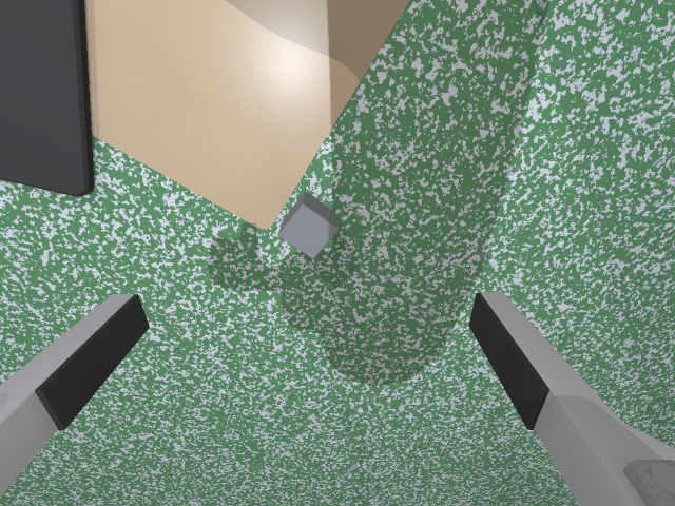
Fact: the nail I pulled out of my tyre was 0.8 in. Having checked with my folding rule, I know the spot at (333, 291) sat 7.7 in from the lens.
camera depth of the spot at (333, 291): 7.7 in
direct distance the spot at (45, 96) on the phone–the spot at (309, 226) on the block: 5 in
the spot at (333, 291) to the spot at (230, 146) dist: 4 in
